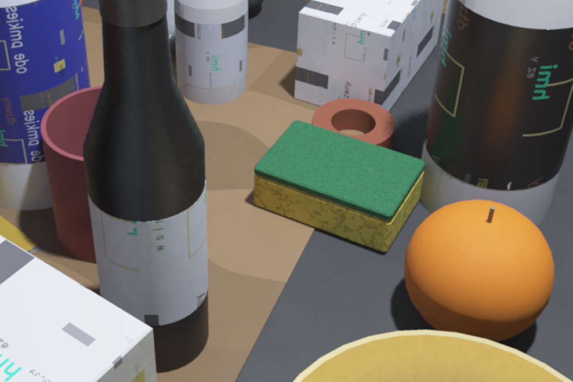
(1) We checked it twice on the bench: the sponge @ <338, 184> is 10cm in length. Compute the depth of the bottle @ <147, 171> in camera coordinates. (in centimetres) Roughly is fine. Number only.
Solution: 42
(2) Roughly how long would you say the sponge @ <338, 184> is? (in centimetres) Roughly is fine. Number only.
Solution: 10
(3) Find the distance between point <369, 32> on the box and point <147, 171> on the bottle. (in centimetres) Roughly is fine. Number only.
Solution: 28
